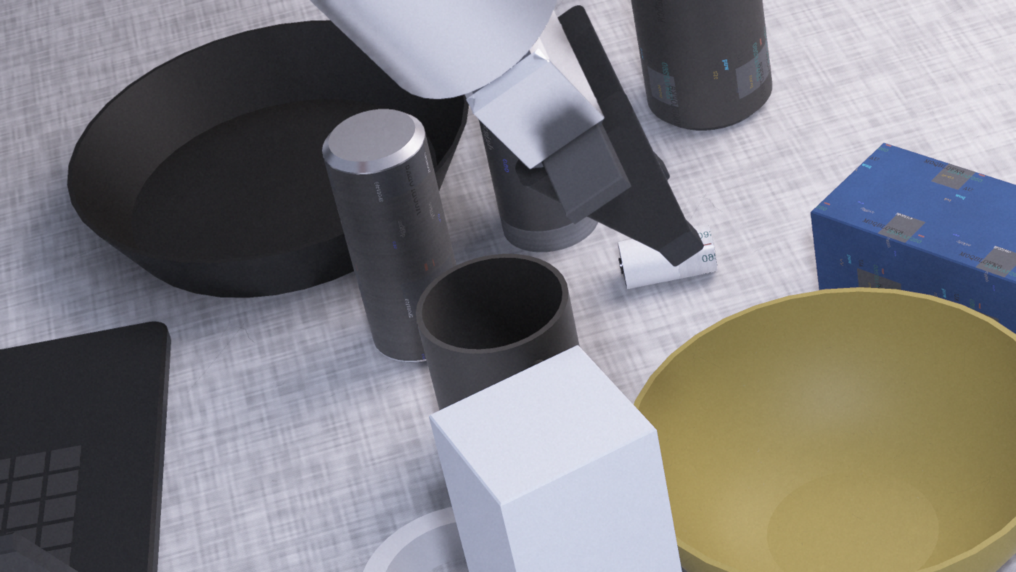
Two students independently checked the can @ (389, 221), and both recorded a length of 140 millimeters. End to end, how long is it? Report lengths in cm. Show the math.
True span ≈ 14.0 cm (as stated)
Answer: 14.0 cm
